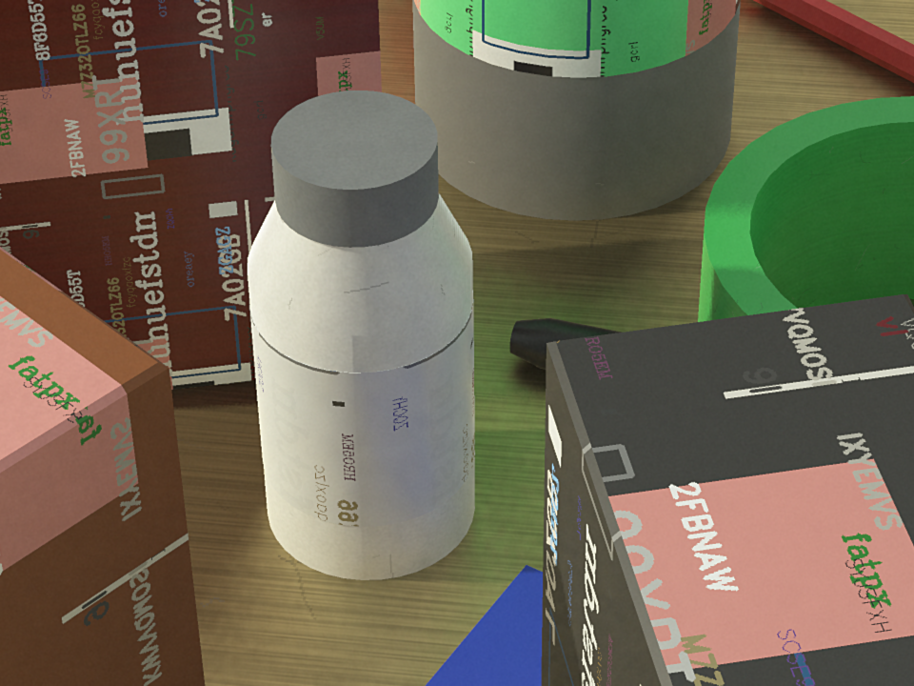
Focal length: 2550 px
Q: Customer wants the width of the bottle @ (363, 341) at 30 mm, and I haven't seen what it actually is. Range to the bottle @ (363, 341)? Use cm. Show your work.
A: True size: about 4.1 cm
Edge pixels: (253, 337), (473, 333)
Apparent size = sqrt((473 - 253)^2 + (337 - 333)^2) = 220 px
Depth = focal length * true size / apparent size = 2550 * 4.1 / 220 = 47.5 cm
